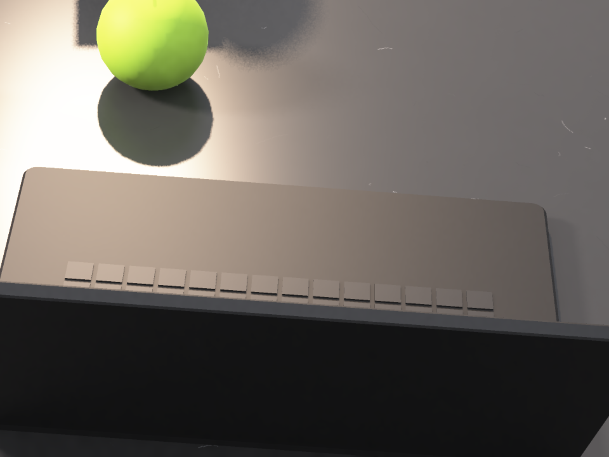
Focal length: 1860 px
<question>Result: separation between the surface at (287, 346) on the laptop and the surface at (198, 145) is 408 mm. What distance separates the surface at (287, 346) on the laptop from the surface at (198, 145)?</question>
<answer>It's 408 mm.</answer>
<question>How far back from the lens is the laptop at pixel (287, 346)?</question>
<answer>896 mm.</answer>
